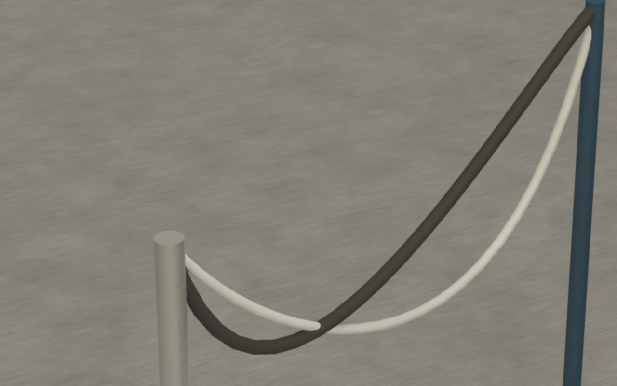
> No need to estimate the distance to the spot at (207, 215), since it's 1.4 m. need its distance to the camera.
1.4 m.
